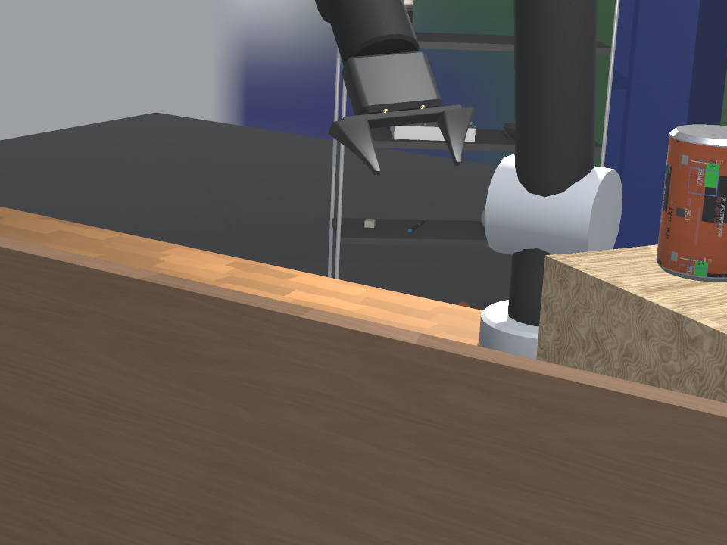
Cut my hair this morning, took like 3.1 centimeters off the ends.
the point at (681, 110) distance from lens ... 364.1 centimeters
